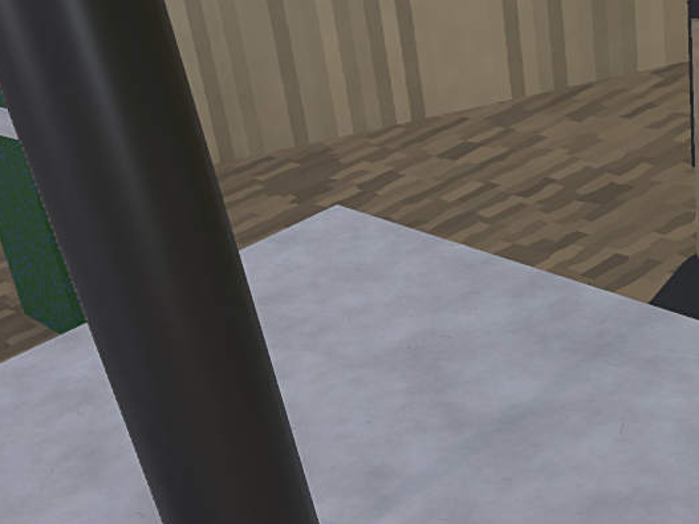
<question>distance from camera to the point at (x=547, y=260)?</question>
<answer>It's roughly 298.2 cm from the lens.</answer>
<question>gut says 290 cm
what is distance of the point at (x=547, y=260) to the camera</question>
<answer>I'd say 298.2 cm.</answer>
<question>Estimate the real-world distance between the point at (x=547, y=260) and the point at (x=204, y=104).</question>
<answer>Estimated: 138.6 cm.</answer>
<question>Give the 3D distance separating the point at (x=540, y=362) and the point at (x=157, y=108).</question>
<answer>About 65.1 cm apart.</answer>
